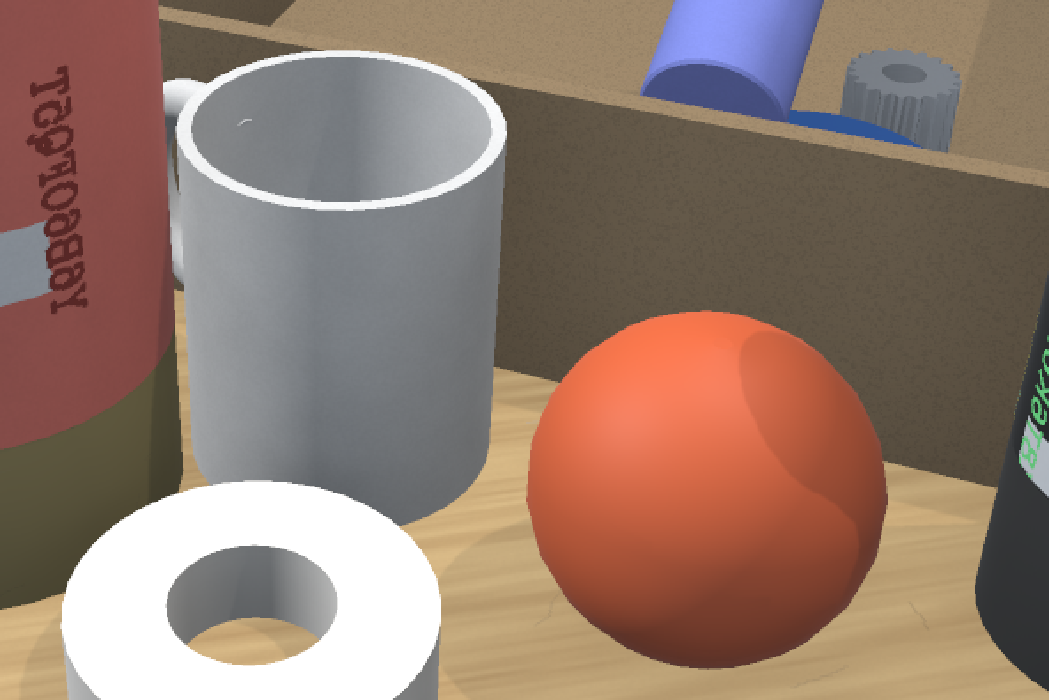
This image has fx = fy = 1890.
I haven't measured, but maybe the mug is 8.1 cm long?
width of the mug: 6.3 cm
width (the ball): 6.4 cm
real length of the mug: 9.5 cm
